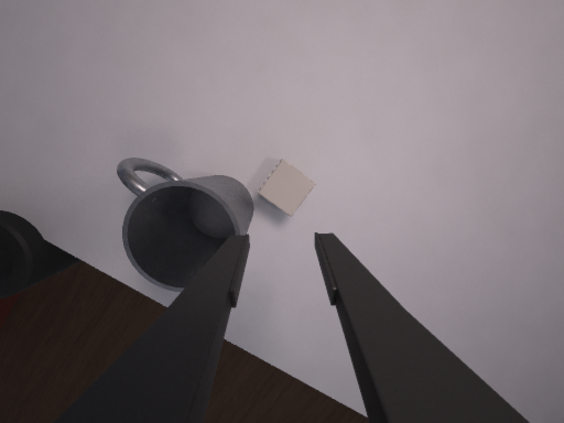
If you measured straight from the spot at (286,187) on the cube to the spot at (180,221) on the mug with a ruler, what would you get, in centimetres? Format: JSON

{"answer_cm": 10.5}

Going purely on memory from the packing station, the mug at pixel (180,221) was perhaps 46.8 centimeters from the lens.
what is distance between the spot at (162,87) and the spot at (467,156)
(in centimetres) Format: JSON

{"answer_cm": 32.3}

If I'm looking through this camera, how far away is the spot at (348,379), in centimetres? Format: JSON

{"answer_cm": 29.7}

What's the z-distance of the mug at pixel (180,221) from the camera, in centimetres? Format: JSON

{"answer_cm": 21.7}

